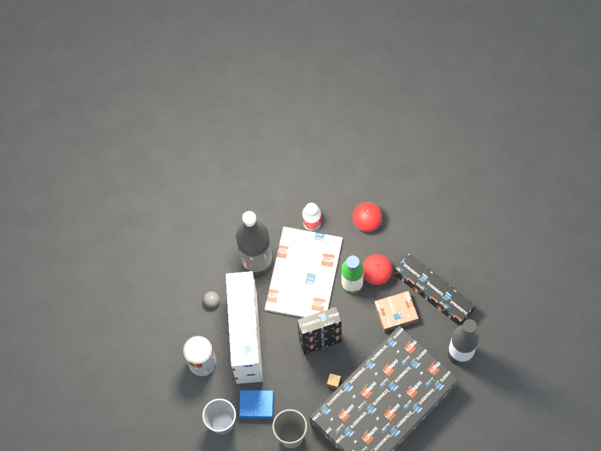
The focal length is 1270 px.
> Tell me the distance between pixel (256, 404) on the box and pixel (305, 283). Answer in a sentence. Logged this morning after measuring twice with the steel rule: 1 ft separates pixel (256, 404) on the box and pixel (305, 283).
In the real scene, pixel (256, 404) on the box and pixel (305, 283) are separated by 1 ft, point to point.
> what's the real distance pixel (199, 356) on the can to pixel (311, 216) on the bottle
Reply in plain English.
Straight-line distance, pixel (199, 356) on the can to pixel (311, 216) on the bottle: 1.4 ft.
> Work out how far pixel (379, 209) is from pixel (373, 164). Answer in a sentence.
Pixel (379, 209) and pixel (373, 164) are 0.5 ft apart.
